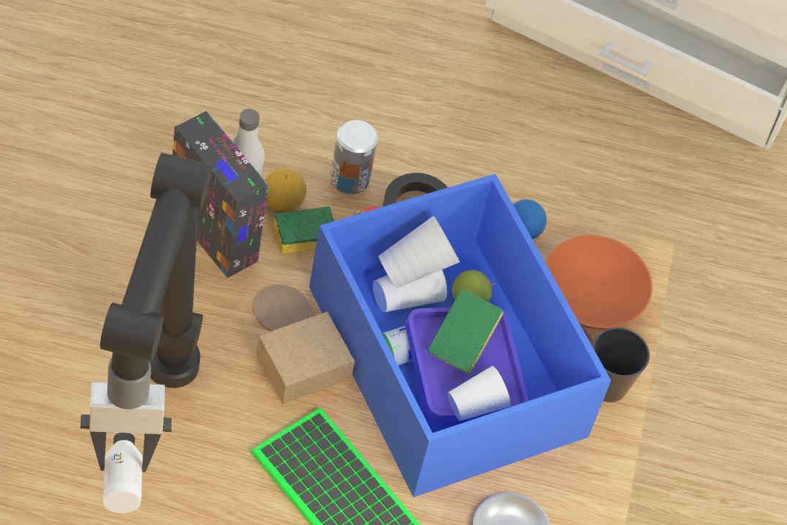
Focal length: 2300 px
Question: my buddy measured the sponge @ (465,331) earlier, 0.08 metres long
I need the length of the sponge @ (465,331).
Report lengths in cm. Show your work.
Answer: Physical size ≈ 8.0 cm (your figure)
Answer: 8.0 cm
